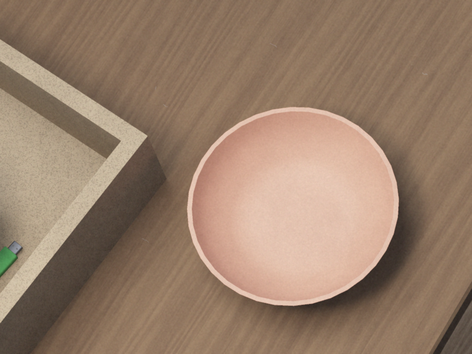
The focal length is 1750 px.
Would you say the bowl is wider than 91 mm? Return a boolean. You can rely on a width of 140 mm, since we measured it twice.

true

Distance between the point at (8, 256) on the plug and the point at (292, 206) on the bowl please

I get 198 mm.

